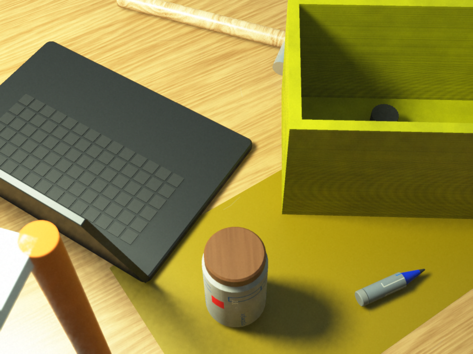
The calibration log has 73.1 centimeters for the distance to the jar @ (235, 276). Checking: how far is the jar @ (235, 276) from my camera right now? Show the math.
Distance from the camera = 73.1 cm (as stated)
So the depth is 73.1 cm.
